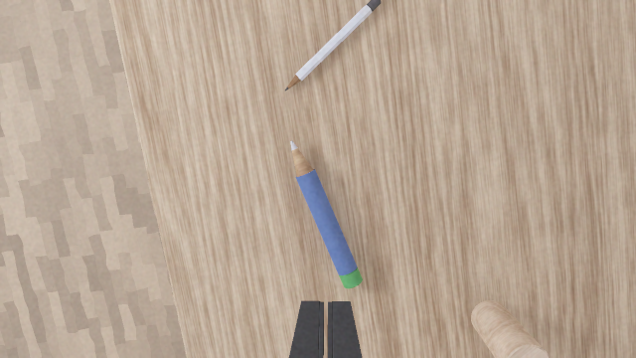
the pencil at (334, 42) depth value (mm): 333
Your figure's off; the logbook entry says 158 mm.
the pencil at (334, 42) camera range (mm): 158
